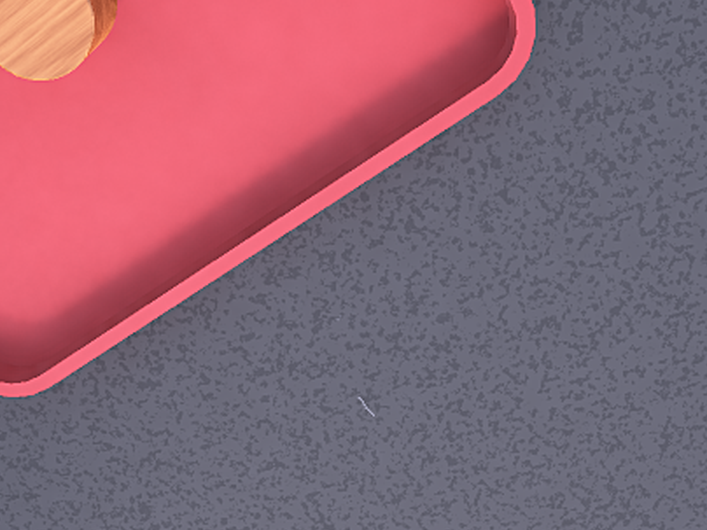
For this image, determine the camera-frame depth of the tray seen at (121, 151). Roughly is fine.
13 inches.
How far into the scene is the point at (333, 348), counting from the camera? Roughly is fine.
14 inches.
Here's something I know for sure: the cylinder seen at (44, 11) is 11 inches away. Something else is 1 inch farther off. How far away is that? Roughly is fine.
12 inches.
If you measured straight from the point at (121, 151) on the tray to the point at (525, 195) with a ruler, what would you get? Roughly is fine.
5 inches.
